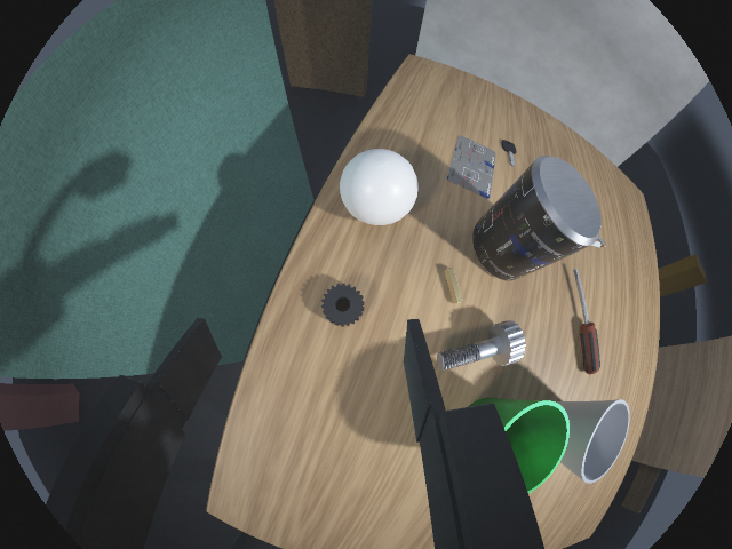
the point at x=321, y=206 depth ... 23.1 centimeters.
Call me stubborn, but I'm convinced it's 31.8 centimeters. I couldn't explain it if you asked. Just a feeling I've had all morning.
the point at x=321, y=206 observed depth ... 23.1 centimeters.
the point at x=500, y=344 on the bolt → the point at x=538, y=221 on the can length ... 10.4 centimeters.
